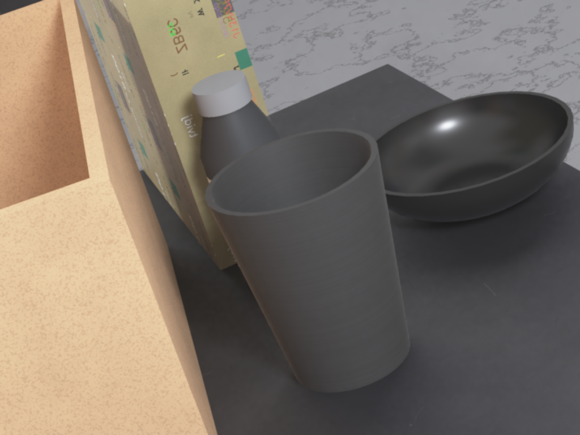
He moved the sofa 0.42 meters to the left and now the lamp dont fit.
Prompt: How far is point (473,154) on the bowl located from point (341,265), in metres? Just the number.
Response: 0.238

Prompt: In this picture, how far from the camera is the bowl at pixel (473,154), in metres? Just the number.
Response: 0.945

